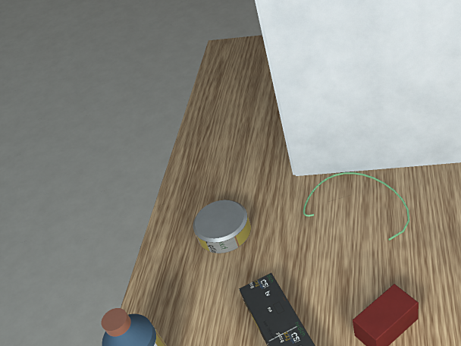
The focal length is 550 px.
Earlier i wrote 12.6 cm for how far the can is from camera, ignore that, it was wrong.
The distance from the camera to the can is 82.5 cm.
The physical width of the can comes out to 8.3 cm.
